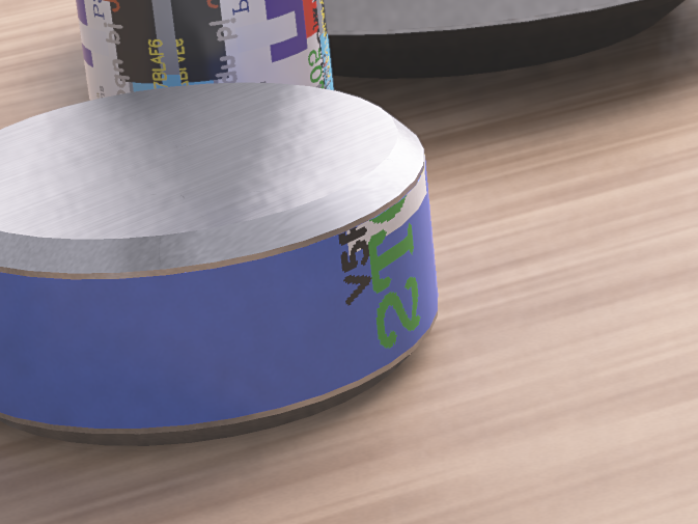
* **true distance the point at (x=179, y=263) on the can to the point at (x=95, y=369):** 2.2 cm
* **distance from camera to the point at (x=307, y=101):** 44.7 cm
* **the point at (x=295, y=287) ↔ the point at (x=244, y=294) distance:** 0.8 cm
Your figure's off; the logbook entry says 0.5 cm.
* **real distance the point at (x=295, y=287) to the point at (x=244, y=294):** 0.5 cm
